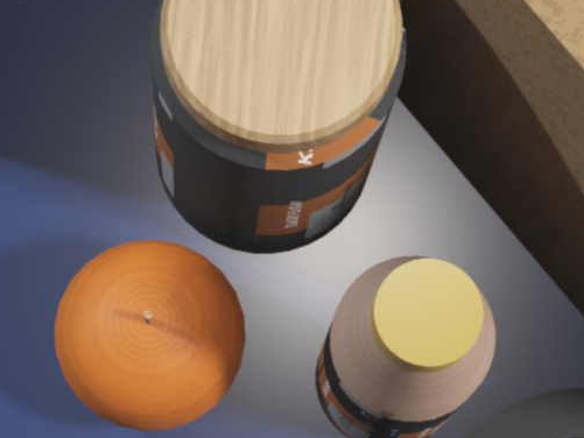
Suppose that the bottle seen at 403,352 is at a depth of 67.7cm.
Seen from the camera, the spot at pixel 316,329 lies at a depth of 82.3cm.
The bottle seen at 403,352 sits 67.7cm from the camera.
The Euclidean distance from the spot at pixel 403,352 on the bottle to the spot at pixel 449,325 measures 1.6cm.
